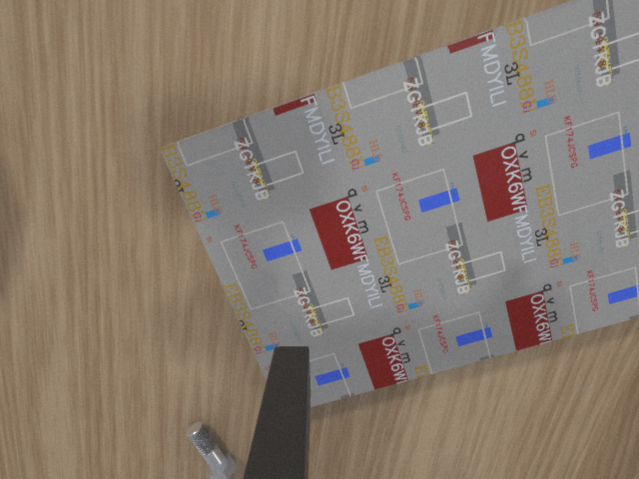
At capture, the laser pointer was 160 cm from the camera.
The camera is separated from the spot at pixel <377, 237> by 17 cm.
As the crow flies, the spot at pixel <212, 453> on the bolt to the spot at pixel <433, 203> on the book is 15 cm.
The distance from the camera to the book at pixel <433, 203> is 16 cm.
